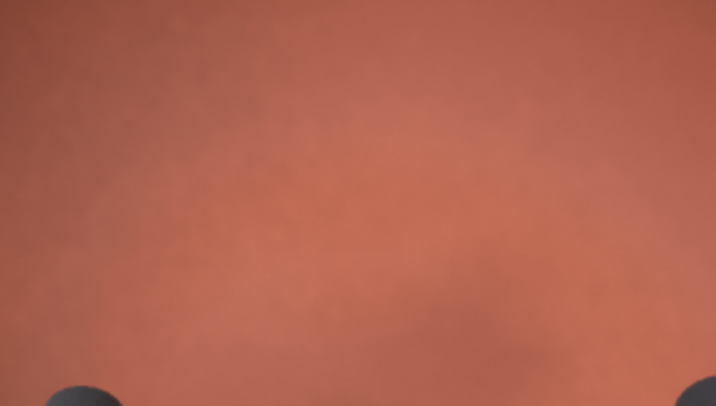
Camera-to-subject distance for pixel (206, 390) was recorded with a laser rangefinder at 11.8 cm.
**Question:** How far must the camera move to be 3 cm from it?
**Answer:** 8.8 cm

